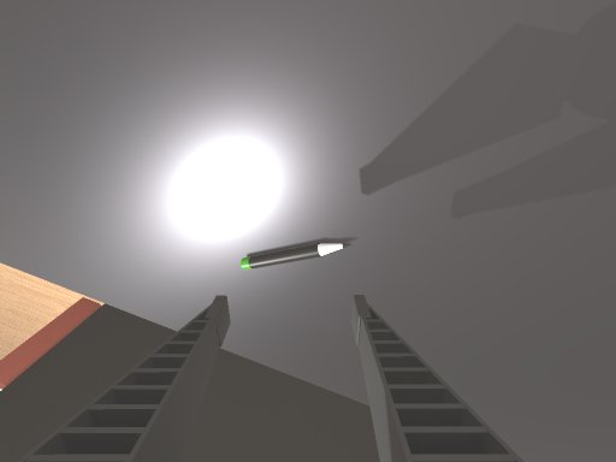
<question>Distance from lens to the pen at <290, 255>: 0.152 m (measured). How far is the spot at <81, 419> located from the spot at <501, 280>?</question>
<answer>about 0.159 m</answer>
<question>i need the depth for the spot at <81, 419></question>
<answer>about 0.057 m</answer>
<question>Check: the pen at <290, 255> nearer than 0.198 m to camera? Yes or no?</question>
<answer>yes</answer>
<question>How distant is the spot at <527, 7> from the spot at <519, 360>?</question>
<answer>about 0.165 m</answer>
